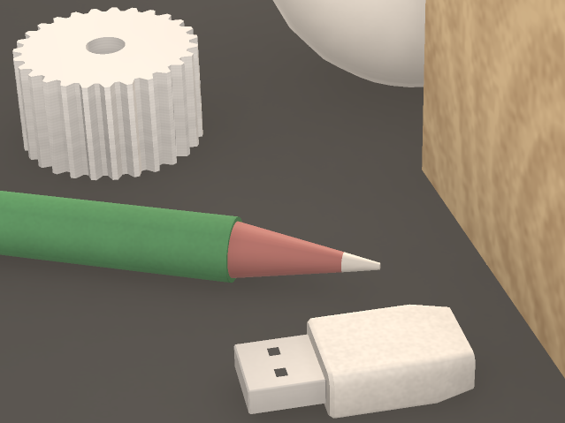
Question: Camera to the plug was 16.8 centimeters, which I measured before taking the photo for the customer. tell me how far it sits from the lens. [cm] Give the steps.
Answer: Distance from the camera = 16.8 cm (your figure)
There's nothing to calculate: the depth is 16.8 cm.
